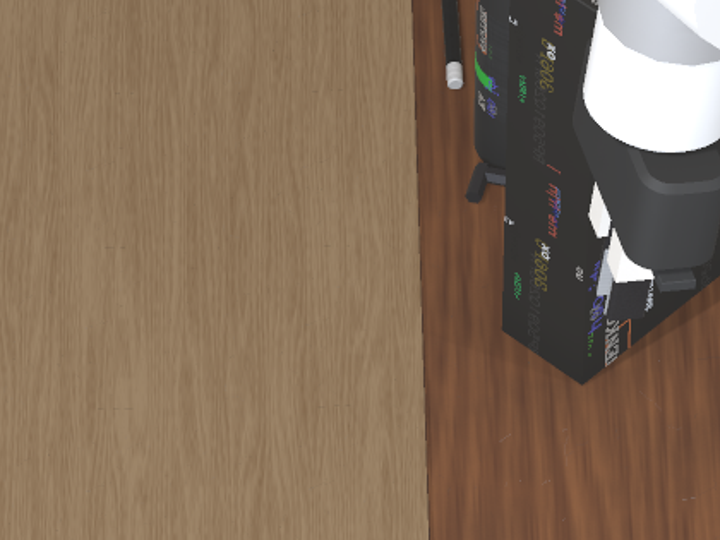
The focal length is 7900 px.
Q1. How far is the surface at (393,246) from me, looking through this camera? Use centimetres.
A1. 549cm

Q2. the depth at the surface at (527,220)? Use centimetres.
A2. 413cm

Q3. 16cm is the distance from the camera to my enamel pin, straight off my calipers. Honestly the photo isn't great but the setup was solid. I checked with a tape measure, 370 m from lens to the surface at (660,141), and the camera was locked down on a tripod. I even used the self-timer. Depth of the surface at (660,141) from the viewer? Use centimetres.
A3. That 370 m doesn't fit this picture. I'd estimate 367cm.

